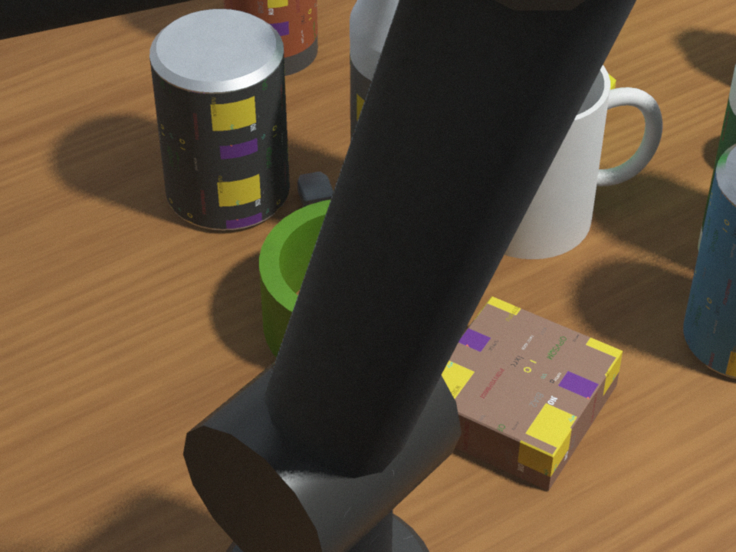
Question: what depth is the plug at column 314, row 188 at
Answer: It's roughly 94 centimetres from the lens.

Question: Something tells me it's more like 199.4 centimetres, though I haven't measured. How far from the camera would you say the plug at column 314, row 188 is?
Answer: That's 94 centimetres.

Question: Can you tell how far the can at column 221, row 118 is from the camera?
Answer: Roughly 86.3 centimetres.

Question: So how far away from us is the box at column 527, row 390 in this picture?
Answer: Maybe 80.4 centimetres.

